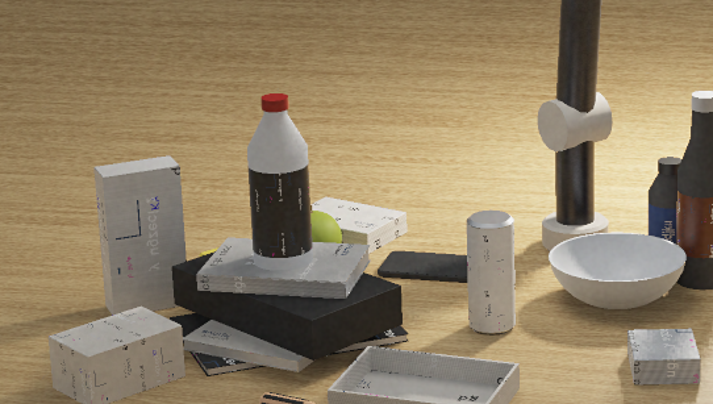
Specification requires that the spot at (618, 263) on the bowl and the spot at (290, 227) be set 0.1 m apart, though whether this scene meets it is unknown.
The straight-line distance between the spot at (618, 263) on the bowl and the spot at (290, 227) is 0.4 m.
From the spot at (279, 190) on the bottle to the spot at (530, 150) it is 0.8 m.
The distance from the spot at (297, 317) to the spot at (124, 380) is 0.2 m.
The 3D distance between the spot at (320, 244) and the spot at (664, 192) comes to 0.4 m.
